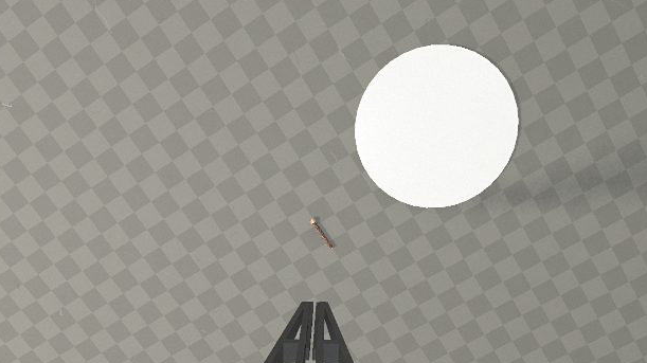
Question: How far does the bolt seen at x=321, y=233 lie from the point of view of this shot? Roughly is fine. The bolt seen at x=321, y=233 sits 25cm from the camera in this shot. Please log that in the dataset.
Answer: 25cm

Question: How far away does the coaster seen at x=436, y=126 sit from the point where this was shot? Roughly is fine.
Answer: 23cm

